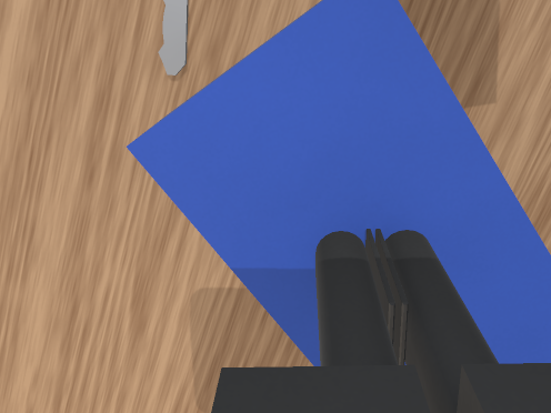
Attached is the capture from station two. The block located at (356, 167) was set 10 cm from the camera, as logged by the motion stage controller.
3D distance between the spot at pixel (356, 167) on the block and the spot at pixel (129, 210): 8 cm
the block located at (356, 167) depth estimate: 10 cm
